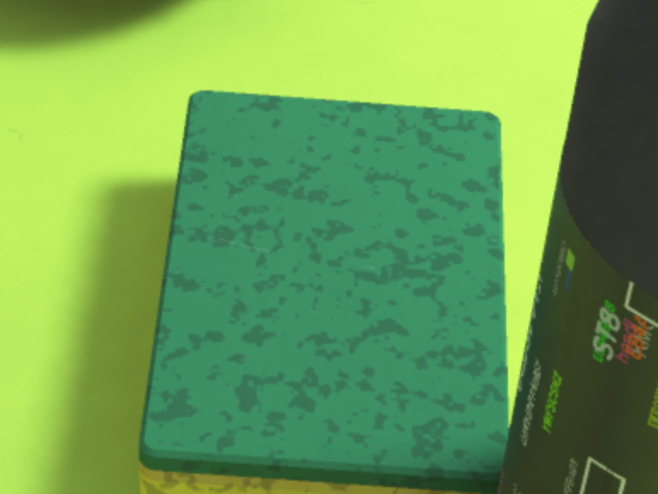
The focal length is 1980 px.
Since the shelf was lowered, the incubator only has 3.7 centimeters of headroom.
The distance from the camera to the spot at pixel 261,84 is 48.8 centimeters.
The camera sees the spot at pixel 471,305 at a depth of 39.9 centimeters.
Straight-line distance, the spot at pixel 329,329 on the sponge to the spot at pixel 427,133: 6.5 centimeters.
